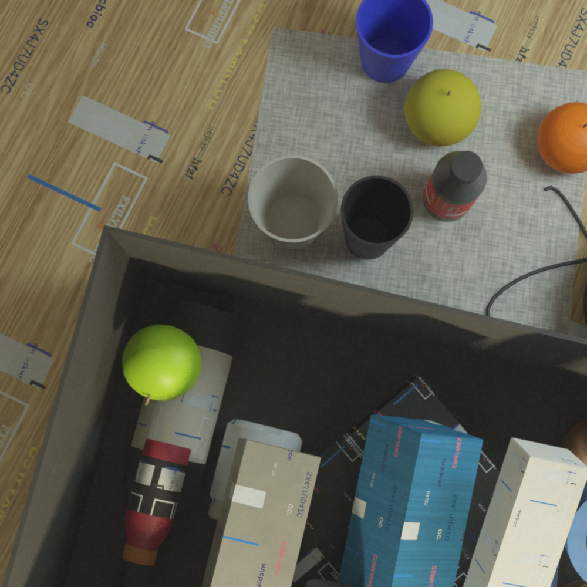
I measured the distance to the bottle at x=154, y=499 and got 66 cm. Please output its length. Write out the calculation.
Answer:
Depth: about 66.0 cm (as stated)
Edge pixels: (137, 563), (168, 443)
Apparent span = sqrt((168 - 137)^2 + (563 - 443)^2) = 124 px
Focal length: about 920 px
True span = depth * apparent span / focal length = 66.0 * 124 / 920 = 8.9 cm
